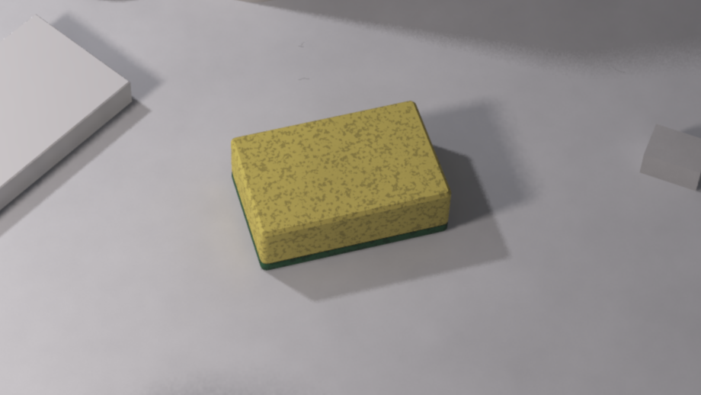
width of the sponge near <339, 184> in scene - 8 centimetres
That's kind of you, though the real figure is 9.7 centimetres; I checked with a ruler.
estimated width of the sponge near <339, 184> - 9.7 centimetres
